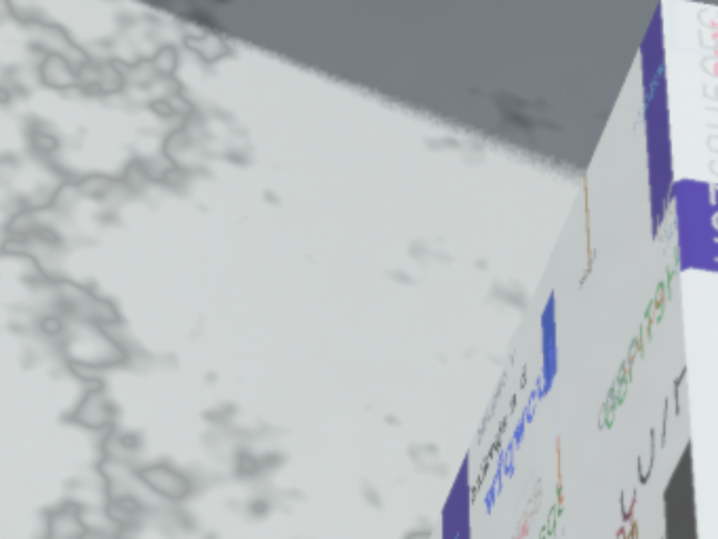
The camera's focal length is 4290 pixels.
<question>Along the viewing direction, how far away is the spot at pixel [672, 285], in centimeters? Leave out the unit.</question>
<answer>42.4</answer>
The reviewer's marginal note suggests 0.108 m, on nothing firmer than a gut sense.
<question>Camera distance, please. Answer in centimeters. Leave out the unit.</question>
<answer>42.4</answer>
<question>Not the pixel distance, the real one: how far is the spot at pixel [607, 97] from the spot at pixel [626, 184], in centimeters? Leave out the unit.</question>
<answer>12.8</answer>
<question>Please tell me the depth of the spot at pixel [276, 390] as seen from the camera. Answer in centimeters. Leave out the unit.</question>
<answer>52.8</answer>
